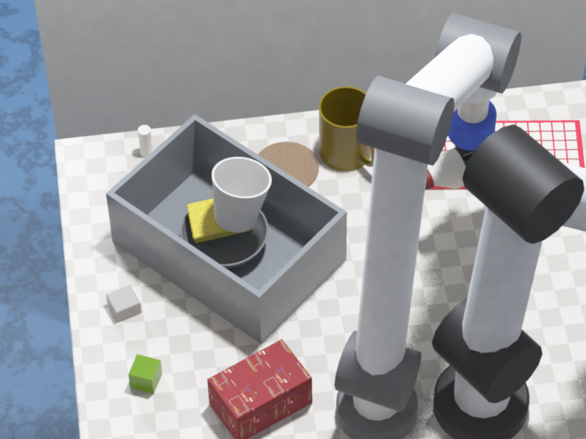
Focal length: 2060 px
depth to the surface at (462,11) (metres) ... 3.55
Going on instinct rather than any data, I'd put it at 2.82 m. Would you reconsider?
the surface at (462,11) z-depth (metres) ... 3.55
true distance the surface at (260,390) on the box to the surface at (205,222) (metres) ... 0.32
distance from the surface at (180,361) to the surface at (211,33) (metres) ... 0.71
